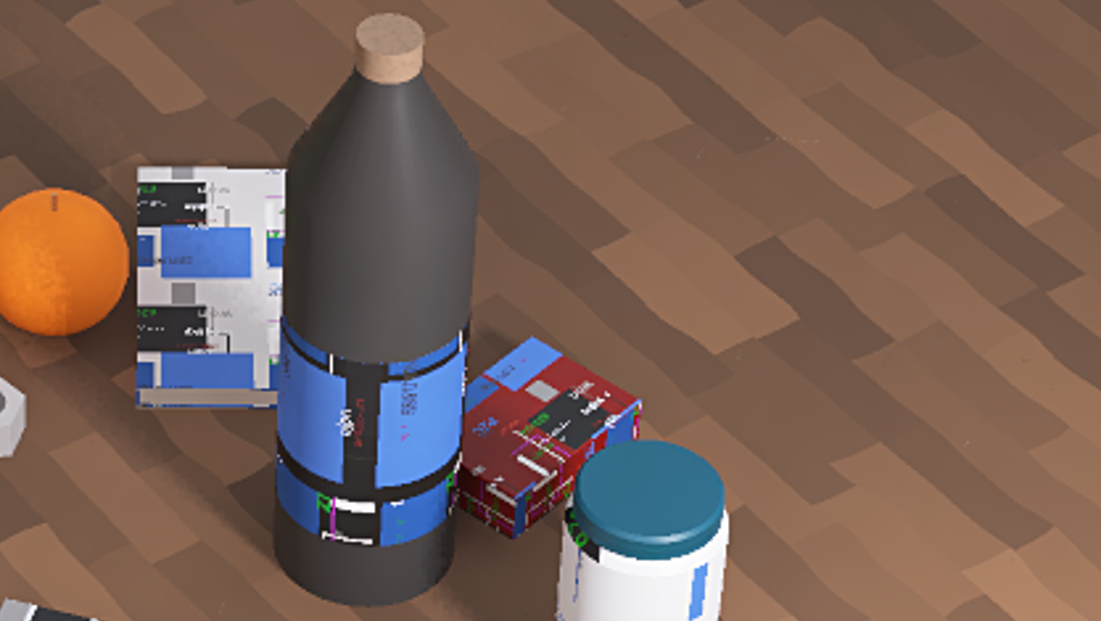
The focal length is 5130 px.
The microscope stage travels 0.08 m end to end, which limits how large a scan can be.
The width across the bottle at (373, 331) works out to 0.09 m.
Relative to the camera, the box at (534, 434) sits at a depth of 2.49 m.
